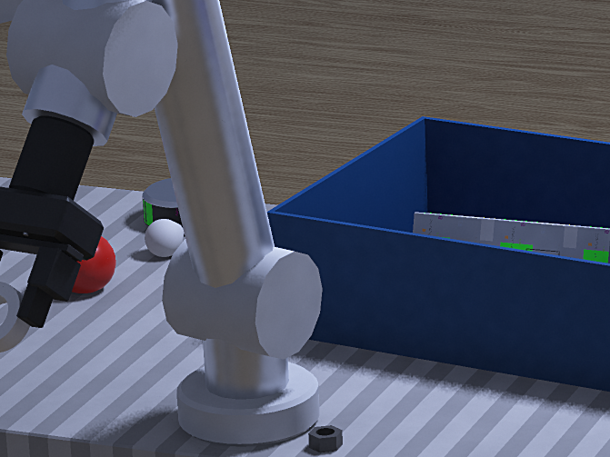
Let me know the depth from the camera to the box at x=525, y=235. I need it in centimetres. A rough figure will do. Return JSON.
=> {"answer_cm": 342}
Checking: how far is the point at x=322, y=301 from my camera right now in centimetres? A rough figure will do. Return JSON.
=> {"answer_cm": 345}
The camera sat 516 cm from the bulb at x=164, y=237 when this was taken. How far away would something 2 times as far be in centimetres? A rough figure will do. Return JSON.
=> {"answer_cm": 1032}
